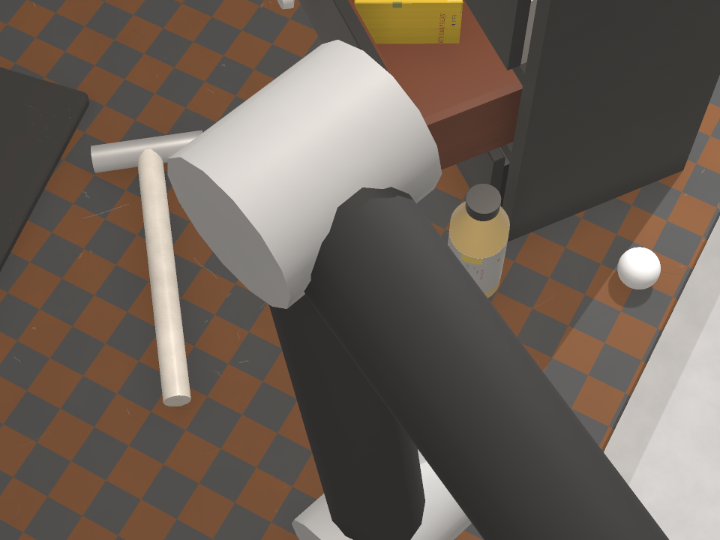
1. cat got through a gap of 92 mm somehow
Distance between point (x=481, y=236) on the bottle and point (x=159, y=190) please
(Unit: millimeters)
roughly 330 mm
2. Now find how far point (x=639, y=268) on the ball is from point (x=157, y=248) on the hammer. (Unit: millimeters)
Roughly 449 mm.
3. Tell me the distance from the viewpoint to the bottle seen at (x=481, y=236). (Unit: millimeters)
That's 1210 mm.
